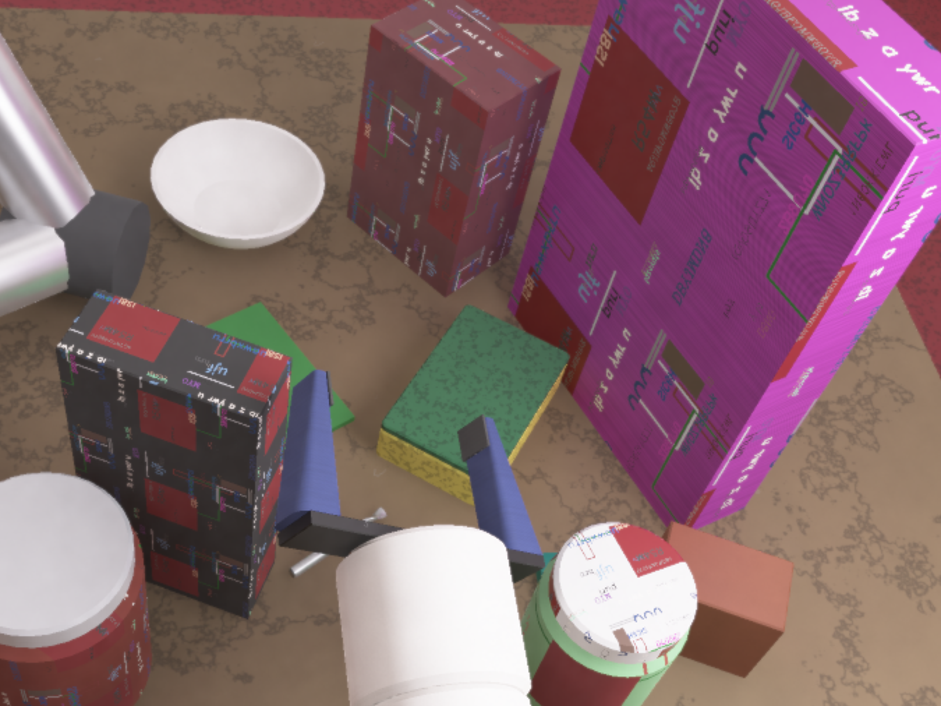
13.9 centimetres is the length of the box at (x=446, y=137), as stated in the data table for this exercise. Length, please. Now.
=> 13.9 centimetres
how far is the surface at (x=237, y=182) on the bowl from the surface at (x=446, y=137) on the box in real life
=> About 15.1 centimetres
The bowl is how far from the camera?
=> About 68 centimetres
